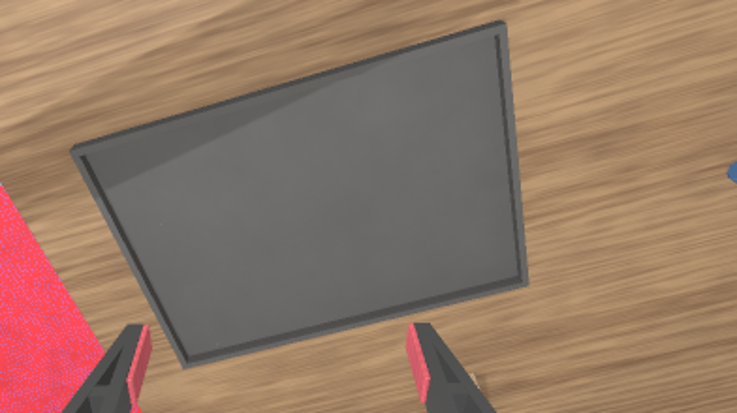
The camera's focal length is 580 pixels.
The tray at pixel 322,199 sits 0.453 meters from the camera.
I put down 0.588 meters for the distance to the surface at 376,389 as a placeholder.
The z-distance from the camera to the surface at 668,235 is 0.525 meters.
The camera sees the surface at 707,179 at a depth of 0.503 meters.
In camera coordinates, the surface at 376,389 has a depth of 0.566 meters.
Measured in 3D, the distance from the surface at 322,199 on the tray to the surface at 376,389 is 0.222 meters.
